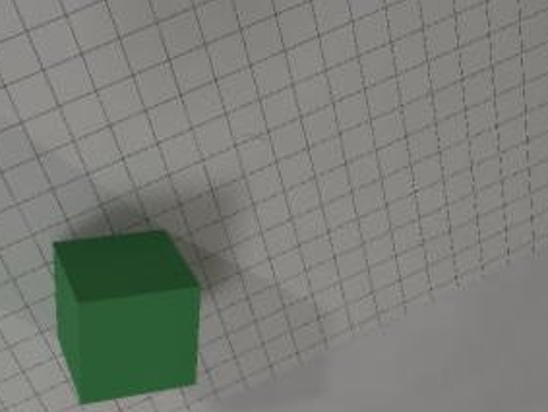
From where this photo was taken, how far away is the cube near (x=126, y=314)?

approximately 21.1 cm

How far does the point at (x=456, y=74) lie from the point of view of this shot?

approximately 25.7 cm

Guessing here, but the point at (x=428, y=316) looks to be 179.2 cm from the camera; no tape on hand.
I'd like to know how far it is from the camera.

approximately 29.7 cm

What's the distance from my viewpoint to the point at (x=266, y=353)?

approximately 27.5 cm

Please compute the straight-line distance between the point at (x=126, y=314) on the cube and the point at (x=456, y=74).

approximately 11.6 cm

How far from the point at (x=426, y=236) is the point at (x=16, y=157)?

approximately 13 cm

